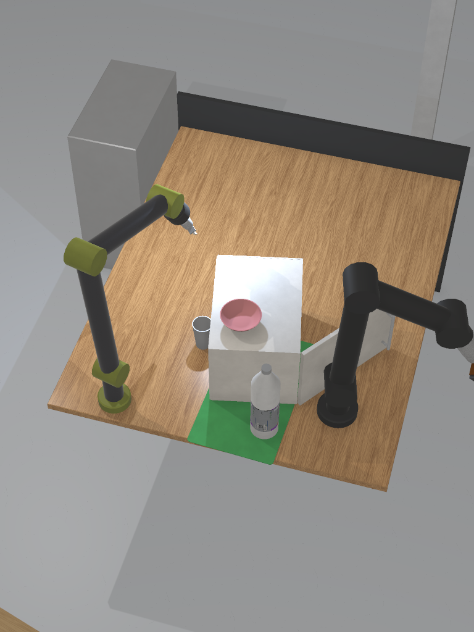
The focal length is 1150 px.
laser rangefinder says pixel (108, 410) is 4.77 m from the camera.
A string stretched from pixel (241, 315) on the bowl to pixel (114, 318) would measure 0.72 m.
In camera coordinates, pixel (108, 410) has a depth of 4.77 m.
